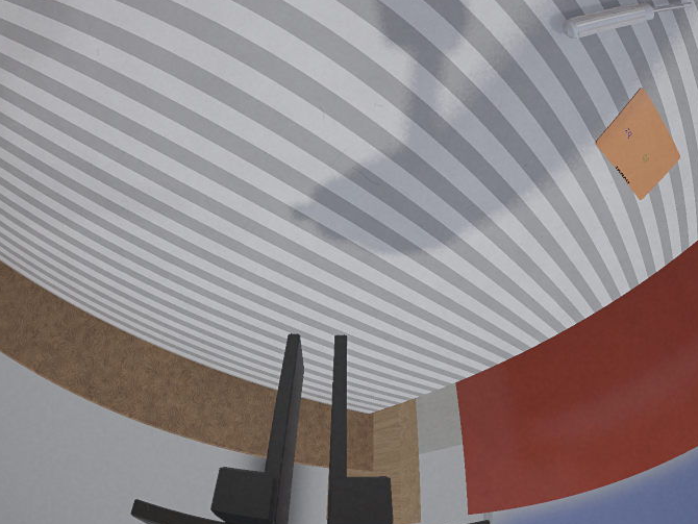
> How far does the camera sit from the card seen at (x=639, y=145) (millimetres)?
150 mm.
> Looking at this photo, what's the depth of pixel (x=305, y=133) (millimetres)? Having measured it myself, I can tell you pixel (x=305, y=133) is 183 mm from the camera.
183 mm.
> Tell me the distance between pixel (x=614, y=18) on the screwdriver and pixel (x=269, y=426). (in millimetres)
596 mm.
